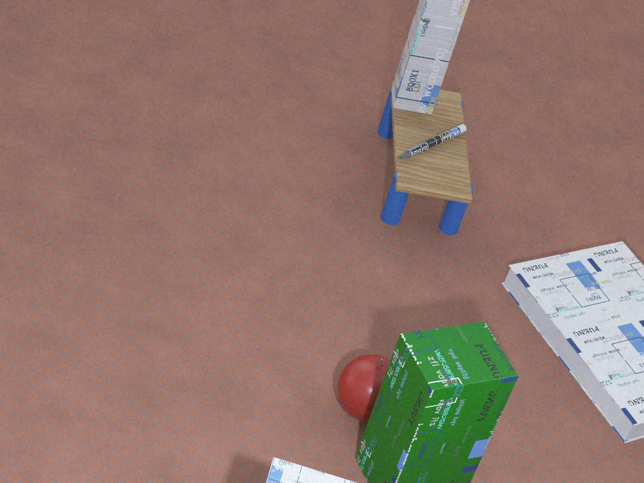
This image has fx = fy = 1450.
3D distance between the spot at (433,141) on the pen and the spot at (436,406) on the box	46.6 cm
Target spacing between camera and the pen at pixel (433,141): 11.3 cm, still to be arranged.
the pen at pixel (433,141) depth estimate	158.7 cm
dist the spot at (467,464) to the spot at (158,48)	69.8 cm
